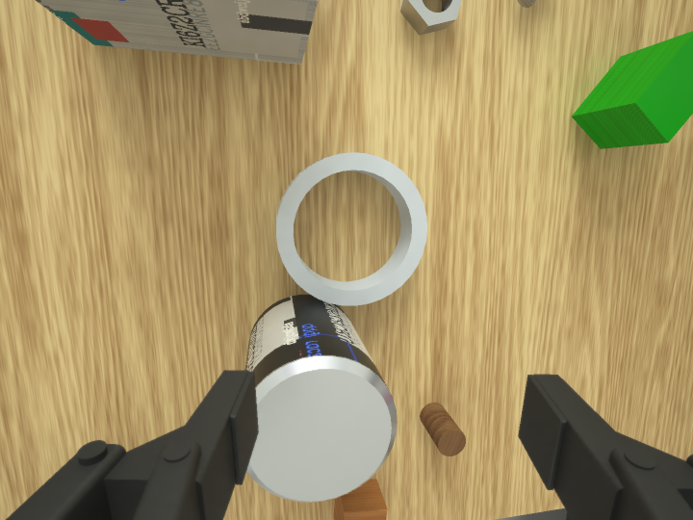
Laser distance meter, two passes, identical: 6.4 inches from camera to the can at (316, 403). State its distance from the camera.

6.4 inches

